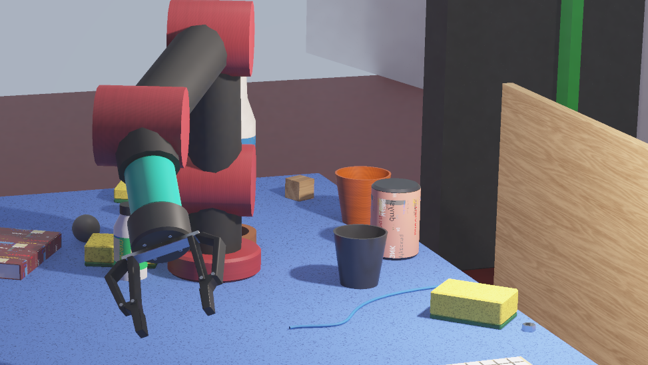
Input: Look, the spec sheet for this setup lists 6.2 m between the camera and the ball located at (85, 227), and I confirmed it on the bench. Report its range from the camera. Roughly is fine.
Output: 6.2 m
